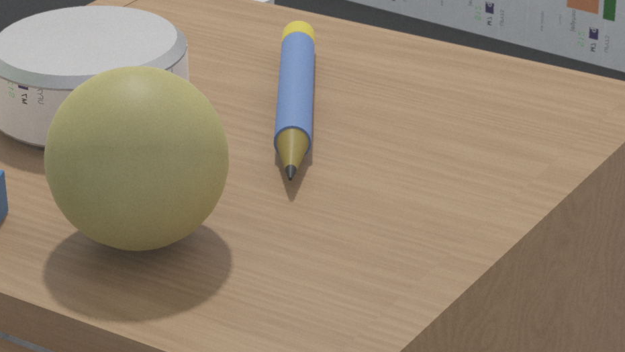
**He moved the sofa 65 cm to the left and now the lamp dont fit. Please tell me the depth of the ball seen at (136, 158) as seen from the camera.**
57 cm from the camera.

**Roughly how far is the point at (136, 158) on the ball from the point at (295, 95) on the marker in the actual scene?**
About 14 cm, straight-line.

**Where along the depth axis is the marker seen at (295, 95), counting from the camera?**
Estimated at 70 cm.

